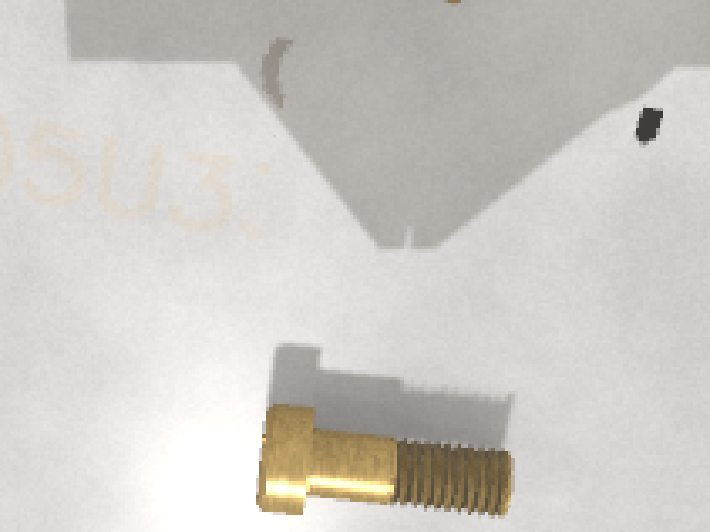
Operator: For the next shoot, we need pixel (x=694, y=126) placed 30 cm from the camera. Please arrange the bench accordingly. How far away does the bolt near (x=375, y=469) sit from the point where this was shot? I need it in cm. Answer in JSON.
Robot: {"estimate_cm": 19.7}
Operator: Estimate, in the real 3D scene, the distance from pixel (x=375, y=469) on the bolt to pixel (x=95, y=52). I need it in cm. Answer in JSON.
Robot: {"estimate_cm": 8.2}
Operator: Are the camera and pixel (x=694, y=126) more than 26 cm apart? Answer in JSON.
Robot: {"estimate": false}
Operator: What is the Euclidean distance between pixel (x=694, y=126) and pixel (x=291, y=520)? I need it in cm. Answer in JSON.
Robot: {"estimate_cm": 10}
